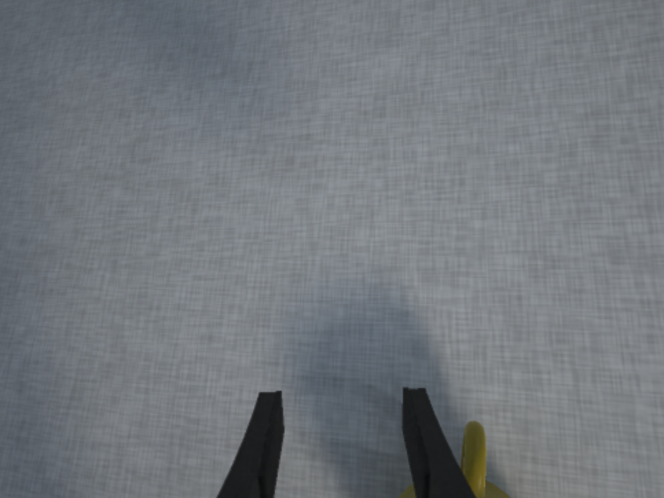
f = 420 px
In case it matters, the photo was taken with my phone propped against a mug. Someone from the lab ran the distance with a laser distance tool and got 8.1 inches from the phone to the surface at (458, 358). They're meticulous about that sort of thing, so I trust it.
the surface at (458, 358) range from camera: 8.1 inches
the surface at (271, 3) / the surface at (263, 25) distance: 0.7 inches
